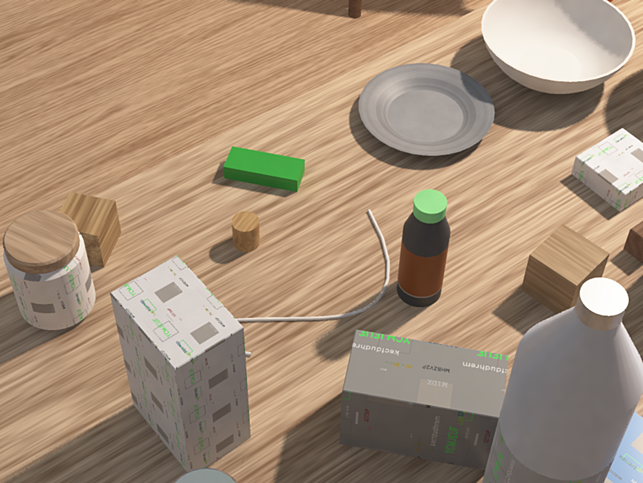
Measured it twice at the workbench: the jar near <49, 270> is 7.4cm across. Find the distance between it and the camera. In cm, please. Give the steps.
Physical span ≈ 7.4 cm (as stated)
Endpoints: (11, 281), (87, 257)
Span in pixels = √((87 - 11)² + (281 - 257)²) = 80 px
Focal length ≈ 1100 px
Distance = focal length × physical span / span in pixels = 1100 × 7.4 / 80 = 101.8 cm
